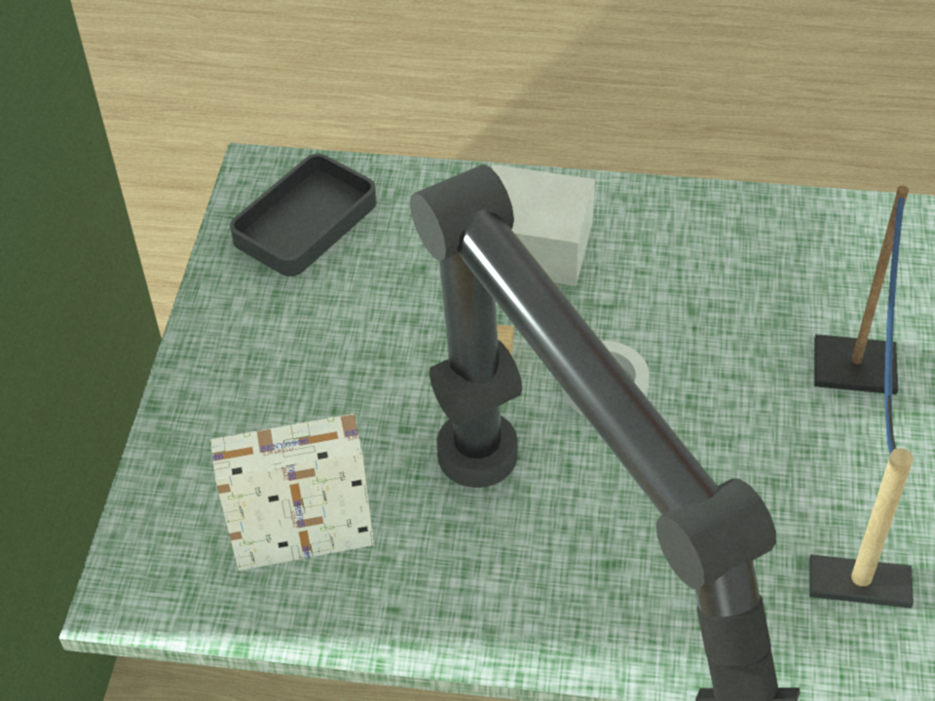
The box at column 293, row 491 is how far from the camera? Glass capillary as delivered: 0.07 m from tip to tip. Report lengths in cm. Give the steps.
Real size ≈ 15.7 cm
Opposite edges: (222, 505), (365, 479)
Size in the image = √((365 - 222)² + (505 - 479)²) = 145 px
Focal length ≈ 1520 px
Distance from the camera = focal length × real size / size in the image = 1520 × 15.7 / 145 = 164.6 cm
